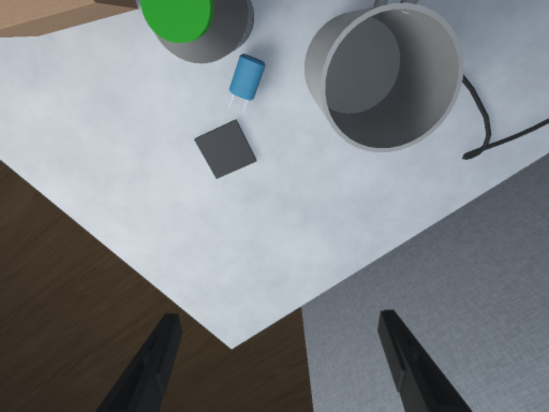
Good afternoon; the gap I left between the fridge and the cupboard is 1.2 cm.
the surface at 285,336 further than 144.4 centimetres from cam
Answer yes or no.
yes
